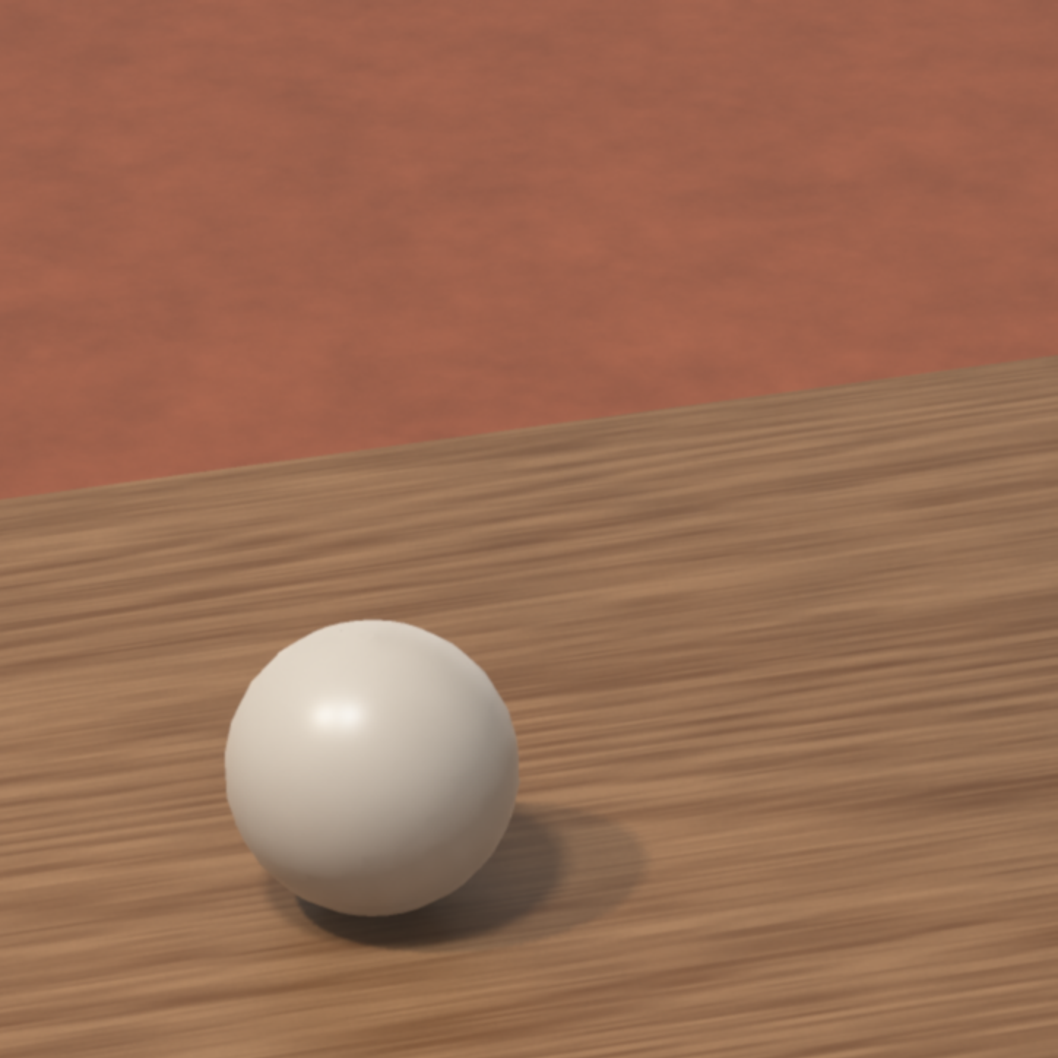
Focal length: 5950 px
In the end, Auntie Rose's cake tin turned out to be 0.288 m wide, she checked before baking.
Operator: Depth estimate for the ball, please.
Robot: Maybe 0.928 m.
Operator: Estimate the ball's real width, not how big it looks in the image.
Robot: I'd say 0.047 m.
